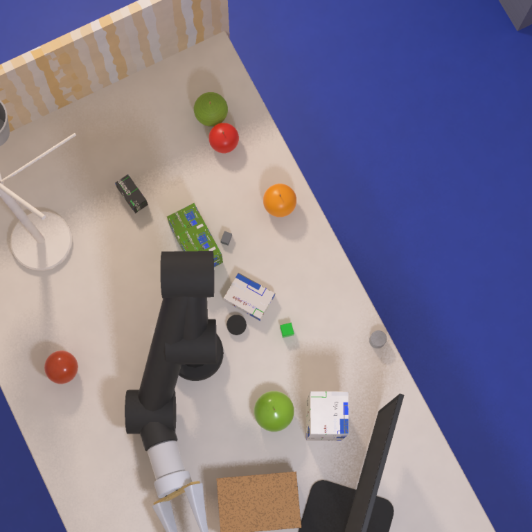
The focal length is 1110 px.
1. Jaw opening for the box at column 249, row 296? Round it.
about 6cm
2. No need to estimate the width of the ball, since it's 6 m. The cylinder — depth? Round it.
about 224cm
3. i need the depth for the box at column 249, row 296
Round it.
about 226cm
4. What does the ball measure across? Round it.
I think there's been a mix-up: it looks like 6cm, not 6 m.
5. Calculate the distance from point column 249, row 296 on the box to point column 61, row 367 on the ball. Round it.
about 40cm
